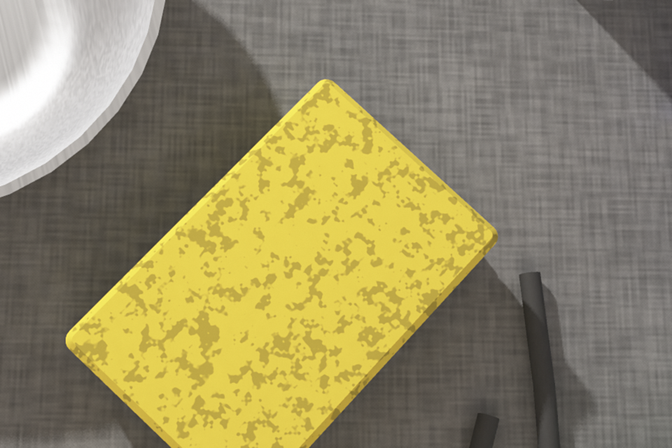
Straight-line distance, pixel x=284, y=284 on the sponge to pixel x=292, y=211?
21 mm
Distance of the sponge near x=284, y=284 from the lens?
331 mm
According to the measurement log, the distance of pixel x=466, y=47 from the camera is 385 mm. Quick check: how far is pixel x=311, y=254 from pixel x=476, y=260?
47 mm
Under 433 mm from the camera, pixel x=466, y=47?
yep
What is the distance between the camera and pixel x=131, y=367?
325 mm
